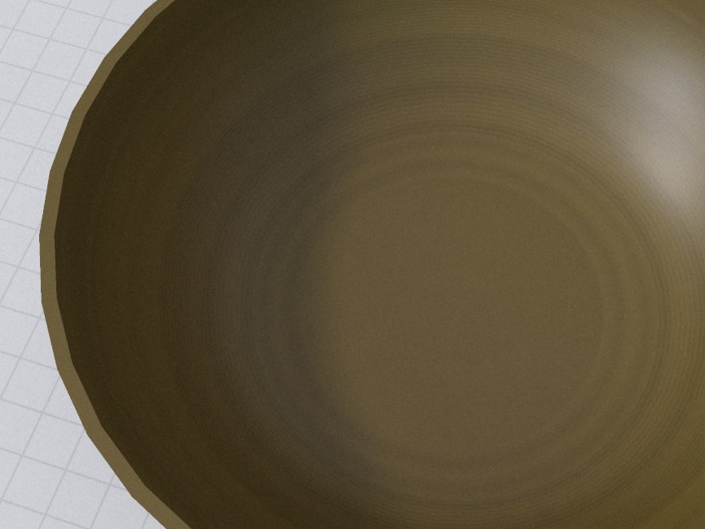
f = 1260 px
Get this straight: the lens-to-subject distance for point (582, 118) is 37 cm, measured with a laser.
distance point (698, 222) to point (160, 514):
17 cm
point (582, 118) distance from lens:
37 cm
